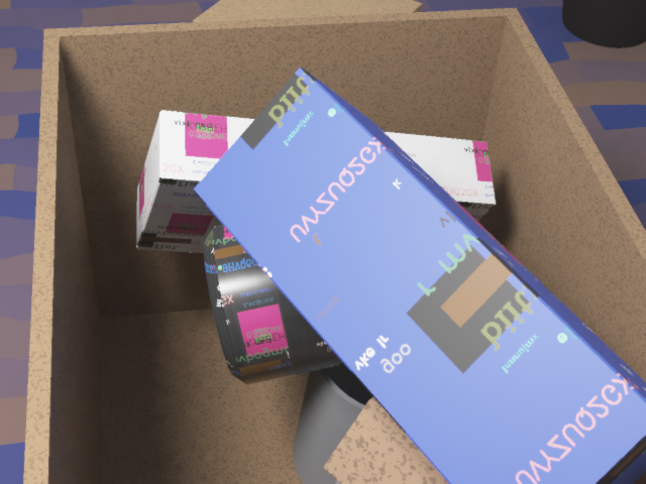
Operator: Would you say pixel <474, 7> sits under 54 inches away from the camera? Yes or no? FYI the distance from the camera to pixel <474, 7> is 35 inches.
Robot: Yes.
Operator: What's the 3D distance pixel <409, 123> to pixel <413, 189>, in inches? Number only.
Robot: 8
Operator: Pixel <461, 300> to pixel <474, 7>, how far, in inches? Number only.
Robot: 24
